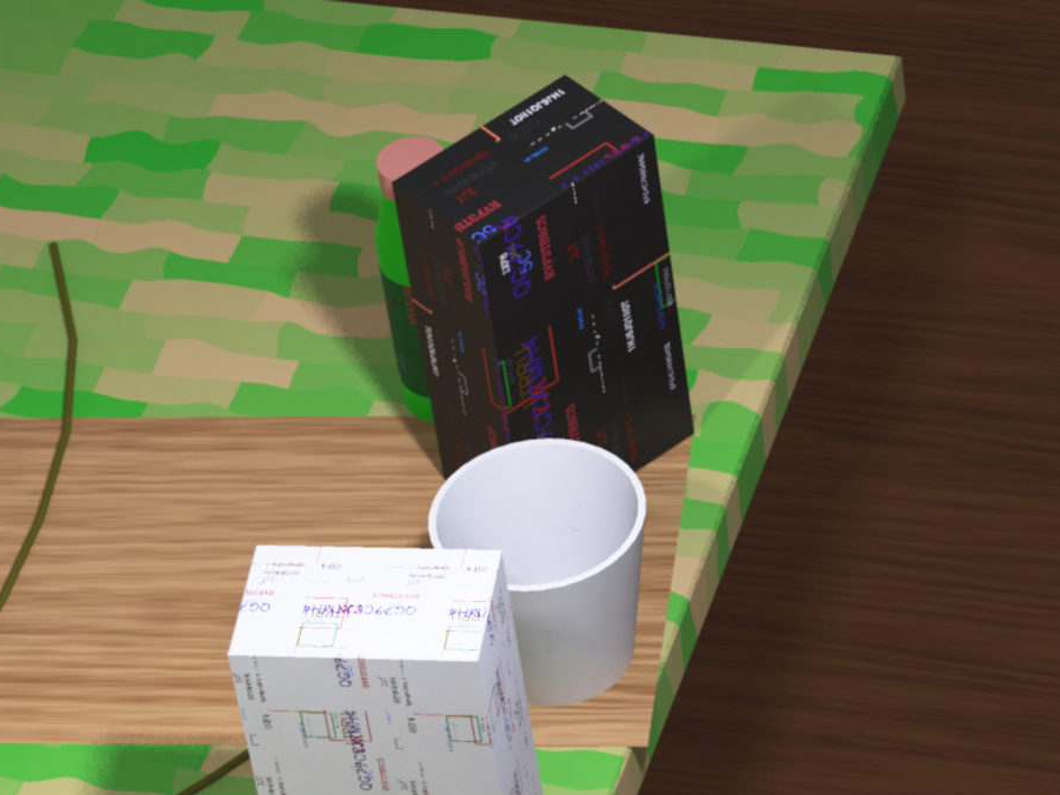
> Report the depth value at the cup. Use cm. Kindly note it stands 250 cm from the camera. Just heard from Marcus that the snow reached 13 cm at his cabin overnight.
250 cm.
